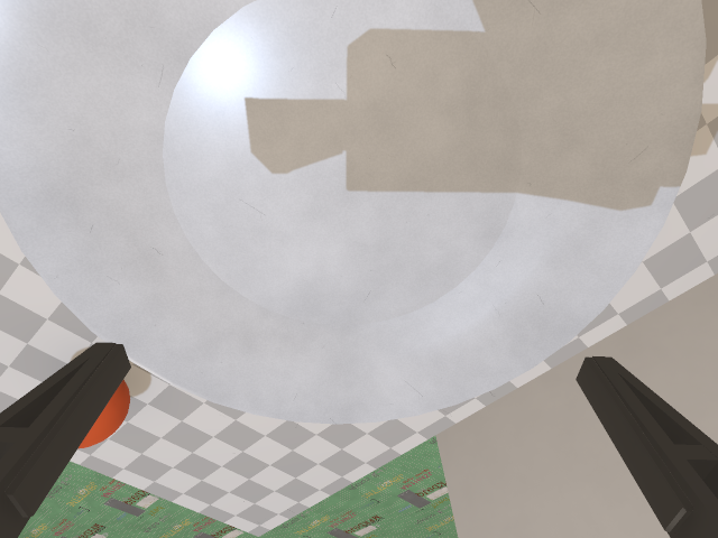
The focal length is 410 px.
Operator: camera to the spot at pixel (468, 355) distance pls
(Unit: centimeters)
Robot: Approximately 21.7 cm
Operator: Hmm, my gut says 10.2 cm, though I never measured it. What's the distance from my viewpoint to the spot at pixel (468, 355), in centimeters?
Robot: Approximately 21.7 cm
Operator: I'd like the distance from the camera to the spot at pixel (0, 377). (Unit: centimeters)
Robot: Approximately 23.5 cm
